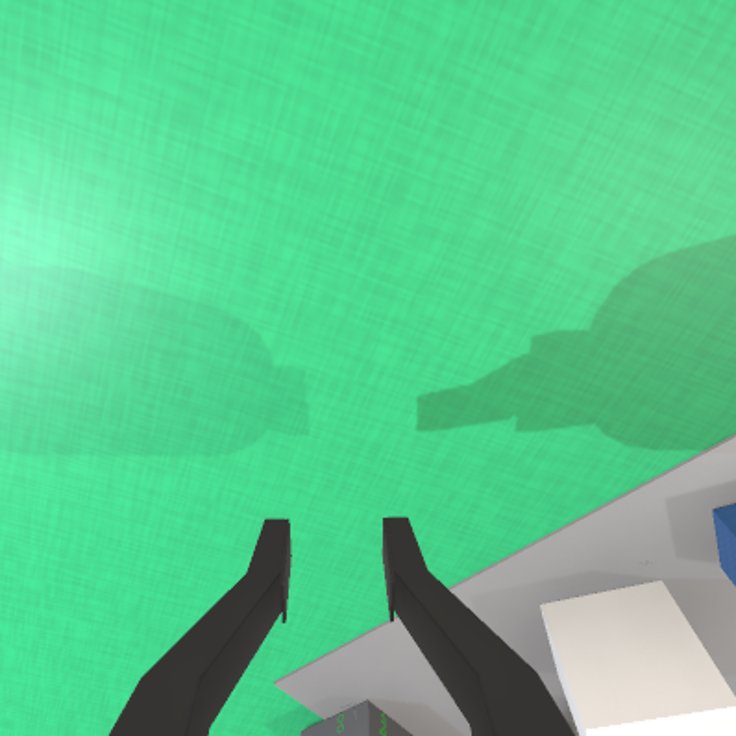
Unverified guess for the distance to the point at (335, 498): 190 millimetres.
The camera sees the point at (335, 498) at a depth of 173 millimetres.
